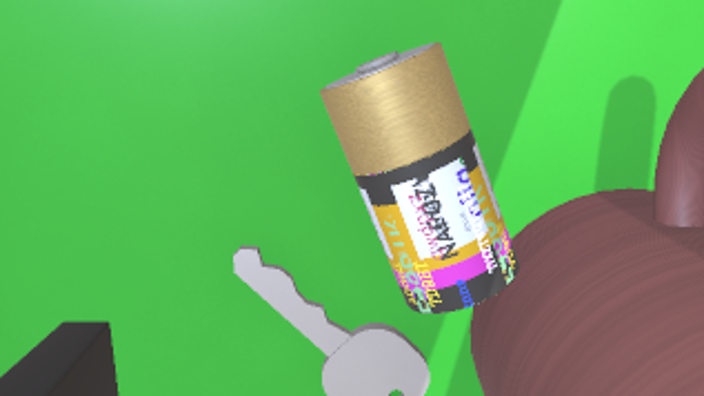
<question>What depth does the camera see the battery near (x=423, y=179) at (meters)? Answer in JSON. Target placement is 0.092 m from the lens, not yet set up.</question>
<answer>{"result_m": 0.121}</answer>
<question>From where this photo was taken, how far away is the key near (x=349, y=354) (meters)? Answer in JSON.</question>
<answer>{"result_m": 0.155}</answer>
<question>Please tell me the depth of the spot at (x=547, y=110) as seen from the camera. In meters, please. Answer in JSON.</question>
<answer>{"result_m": 0.143}</answer>
